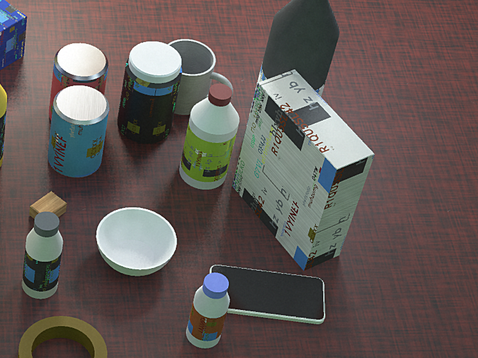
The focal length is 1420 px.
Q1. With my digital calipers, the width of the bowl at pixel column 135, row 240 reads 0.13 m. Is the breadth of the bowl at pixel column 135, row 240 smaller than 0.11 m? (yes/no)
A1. no

